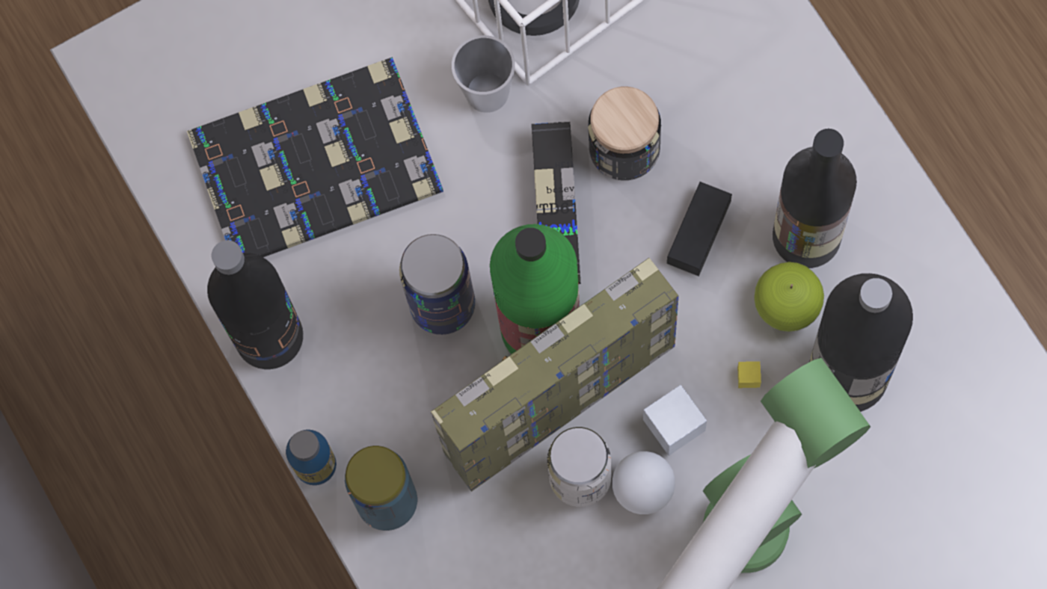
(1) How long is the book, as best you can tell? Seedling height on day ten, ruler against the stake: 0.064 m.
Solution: about 0.24 m
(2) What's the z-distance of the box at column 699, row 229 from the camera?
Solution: about 2.69 m
